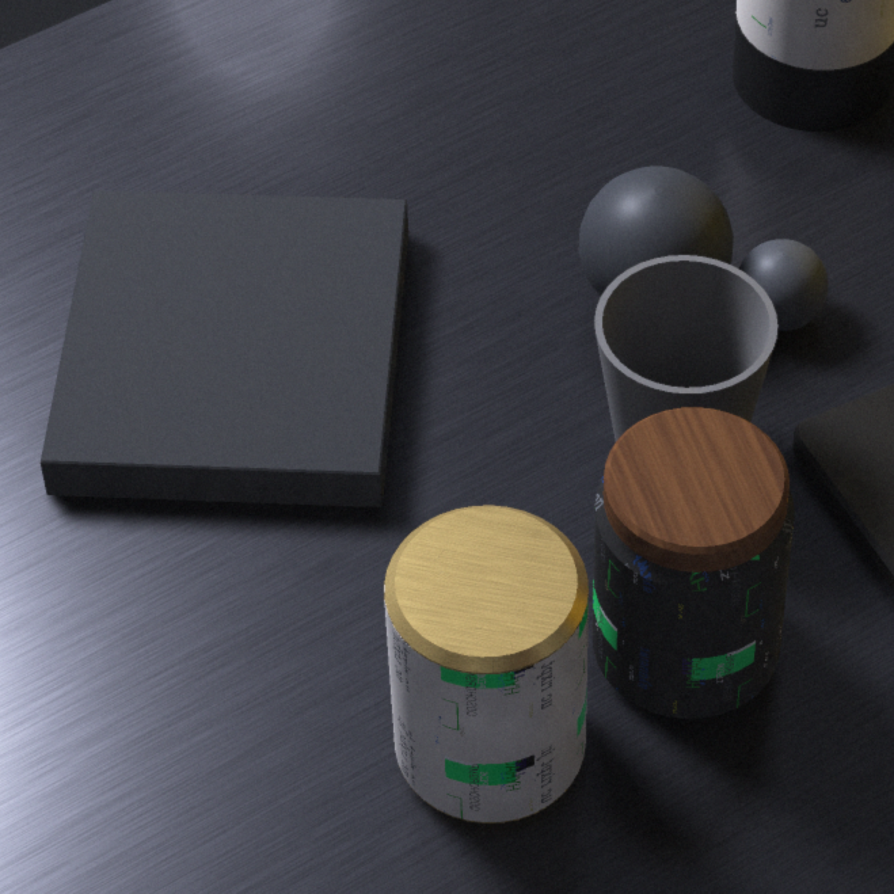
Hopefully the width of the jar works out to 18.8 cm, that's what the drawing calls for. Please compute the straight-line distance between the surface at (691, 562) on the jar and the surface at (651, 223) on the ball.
21 cm.
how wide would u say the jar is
7.1 cm.
